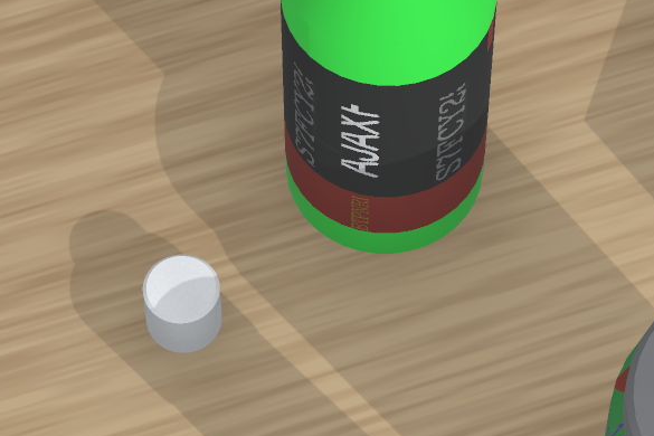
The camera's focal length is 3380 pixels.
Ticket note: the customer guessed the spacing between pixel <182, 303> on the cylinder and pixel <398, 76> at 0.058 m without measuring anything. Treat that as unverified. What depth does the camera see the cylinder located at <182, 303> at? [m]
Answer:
roughly 1.088 m
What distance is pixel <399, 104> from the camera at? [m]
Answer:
roughly 1.034 m
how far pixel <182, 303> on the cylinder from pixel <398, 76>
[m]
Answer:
roughly 0.12 m
